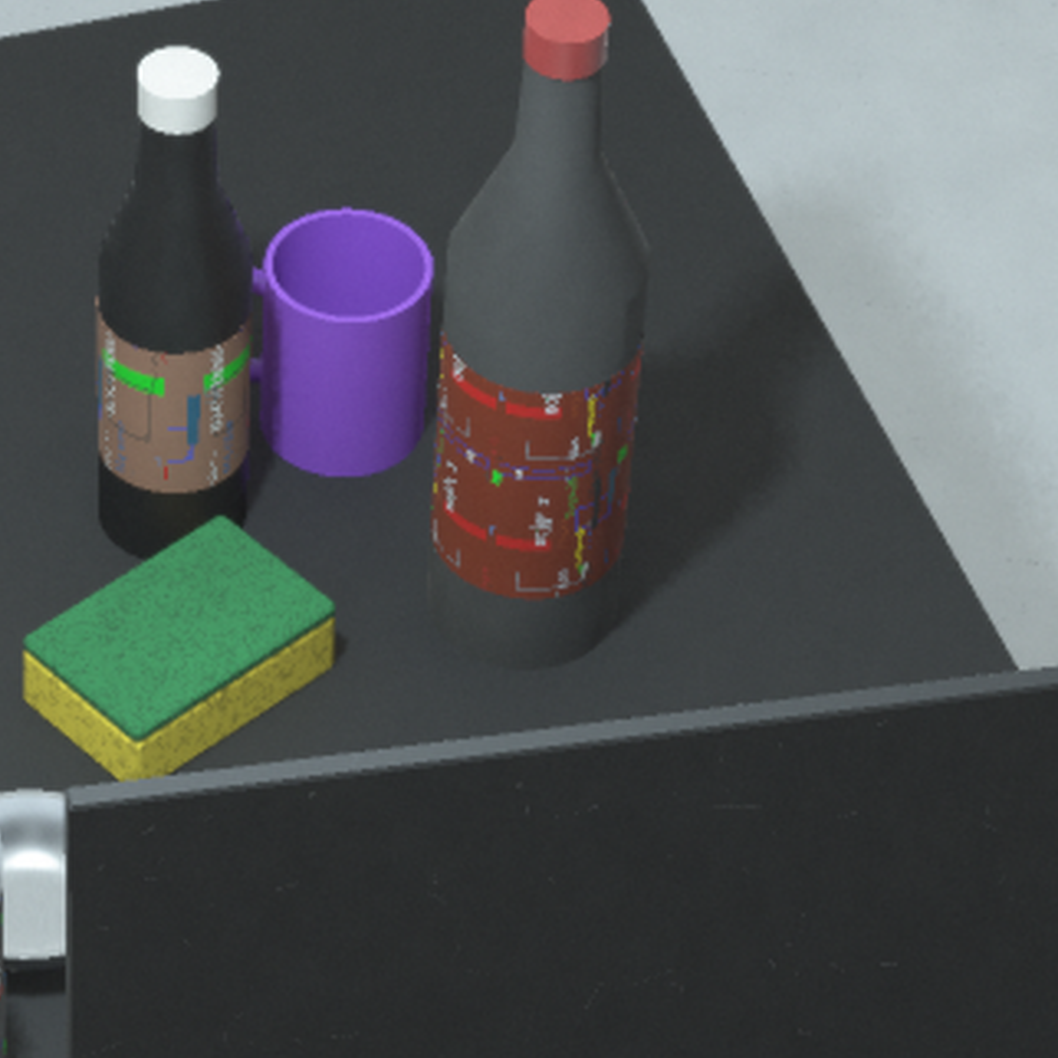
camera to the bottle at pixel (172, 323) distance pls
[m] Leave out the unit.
2.07
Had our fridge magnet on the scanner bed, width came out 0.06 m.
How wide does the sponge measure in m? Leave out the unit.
0.07
